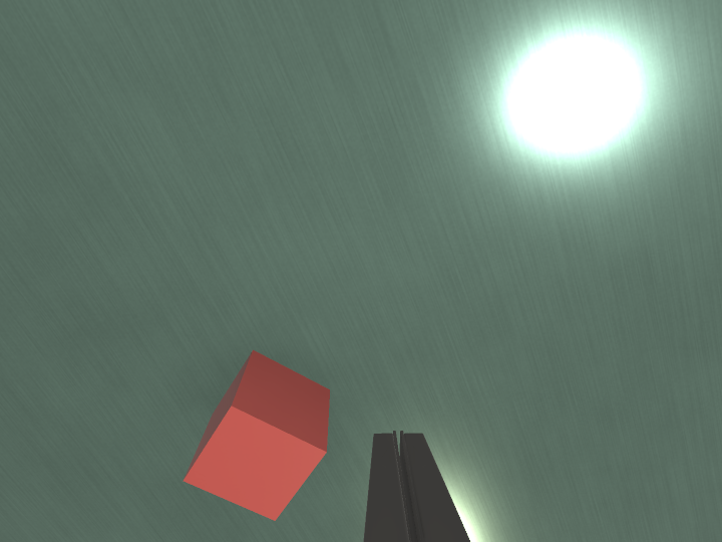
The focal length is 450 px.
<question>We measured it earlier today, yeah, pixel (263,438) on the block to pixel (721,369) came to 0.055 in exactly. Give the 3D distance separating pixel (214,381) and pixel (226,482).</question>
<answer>1.2 in.</answer>
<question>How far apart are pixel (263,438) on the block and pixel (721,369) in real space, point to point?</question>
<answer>0.055 in can't be right. It looks like about 5.5 in.</answer>
